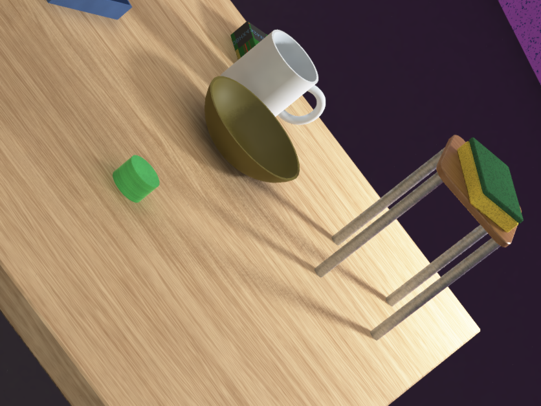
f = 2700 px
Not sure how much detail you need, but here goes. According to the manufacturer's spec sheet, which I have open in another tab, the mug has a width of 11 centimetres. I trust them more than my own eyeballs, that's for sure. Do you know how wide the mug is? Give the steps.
Actual span: about 11.0 cm (from the question)
No estimate is needed, so the answer is 11.0 cm.
